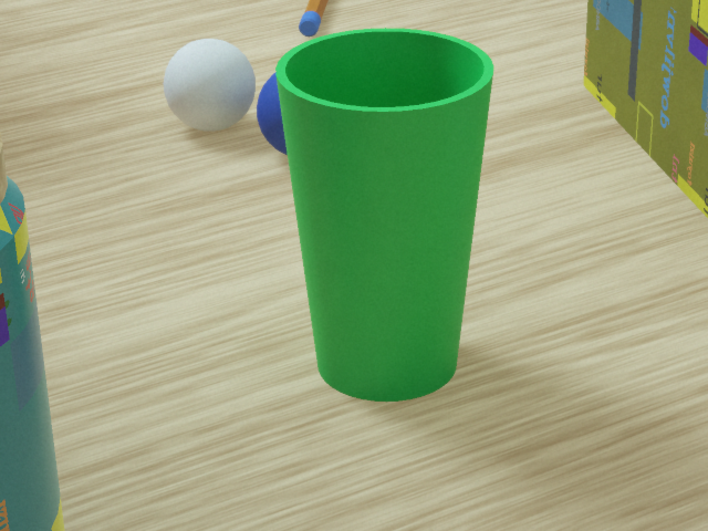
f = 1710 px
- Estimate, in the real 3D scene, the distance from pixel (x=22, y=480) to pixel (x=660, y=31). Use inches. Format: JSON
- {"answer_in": 14.1}
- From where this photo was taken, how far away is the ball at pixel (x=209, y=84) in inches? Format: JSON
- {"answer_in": 28.4}
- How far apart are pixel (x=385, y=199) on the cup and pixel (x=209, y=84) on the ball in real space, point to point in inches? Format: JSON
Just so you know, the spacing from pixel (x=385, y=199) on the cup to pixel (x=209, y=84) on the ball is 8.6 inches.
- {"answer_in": 8.6}
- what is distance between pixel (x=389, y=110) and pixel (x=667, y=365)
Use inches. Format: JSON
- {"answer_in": 5.5}
